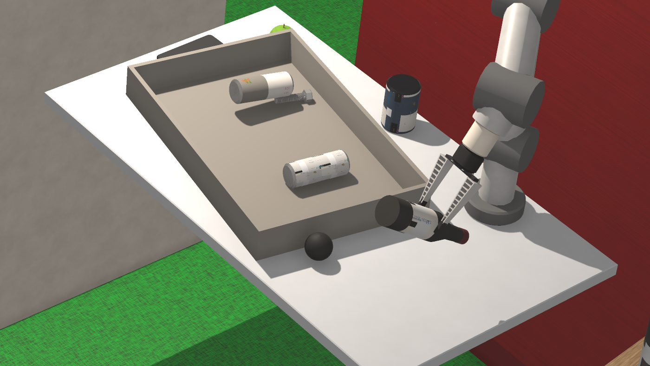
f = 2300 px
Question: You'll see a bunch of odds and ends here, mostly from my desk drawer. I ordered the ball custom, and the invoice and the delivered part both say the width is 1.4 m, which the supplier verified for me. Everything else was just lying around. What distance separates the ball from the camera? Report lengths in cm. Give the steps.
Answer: 1.4 m can't be right, so I'll go by the picture.
Real size ≈ 5.5 cm
Endpoints: (308, 256), (328, 236)
Size in the image = √((328 - 308)² + (256 - 236)²) = 28 px
Distance from the camera = focal length · real size / size in the image = 2300 · 5.5 / 28 = 451.8 cm
